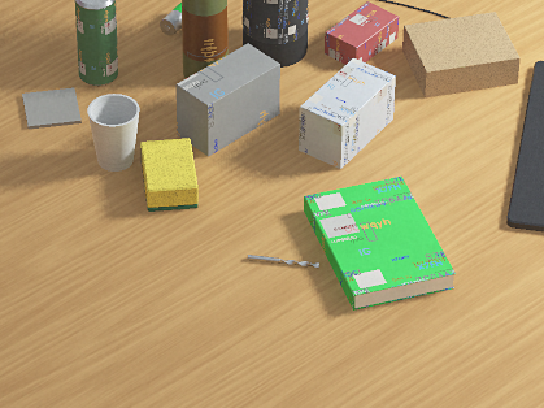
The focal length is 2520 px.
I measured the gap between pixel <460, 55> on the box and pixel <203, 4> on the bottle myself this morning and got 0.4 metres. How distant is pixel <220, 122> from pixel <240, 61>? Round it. 0.1 metres
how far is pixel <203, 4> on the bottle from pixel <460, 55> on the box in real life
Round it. 0.4 metres
